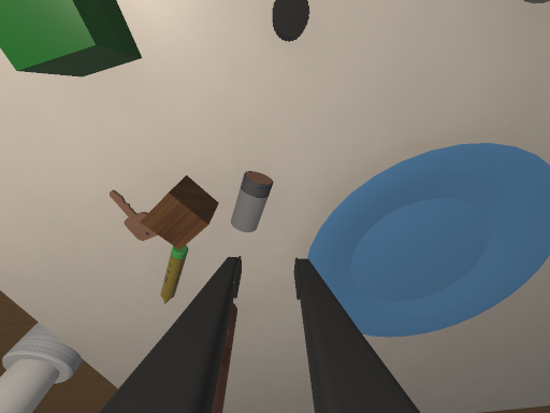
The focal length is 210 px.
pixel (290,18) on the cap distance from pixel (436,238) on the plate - 24.3 centimetres
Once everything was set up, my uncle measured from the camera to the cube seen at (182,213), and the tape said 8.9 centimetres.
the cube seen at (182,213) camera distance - 8.9 centimetres
